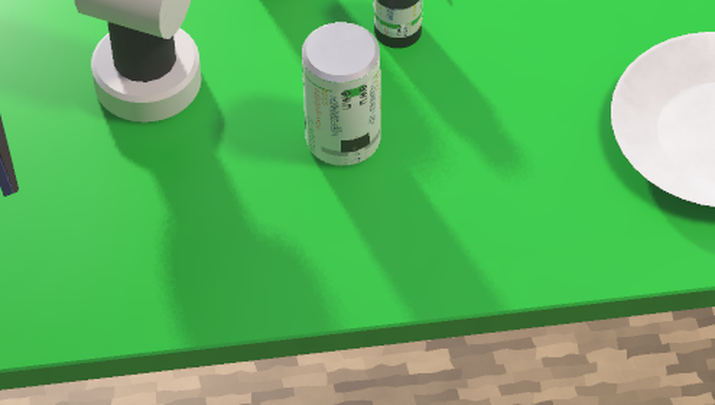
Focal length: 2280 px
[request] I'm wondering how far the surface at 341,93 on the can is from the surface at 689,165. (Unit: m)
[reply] 0.3 m
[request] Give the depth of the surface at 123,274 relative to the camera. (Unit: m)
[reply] 1.9 m
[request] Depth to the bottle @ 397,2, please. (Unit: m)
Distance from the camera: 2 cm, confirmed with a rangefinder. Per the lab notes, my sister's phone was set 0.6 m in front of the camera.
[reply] I think there's been a mix-up: it looks like 2 m, not 2 cm.
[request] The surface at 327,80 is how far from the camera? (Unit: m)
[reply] 1.9 m
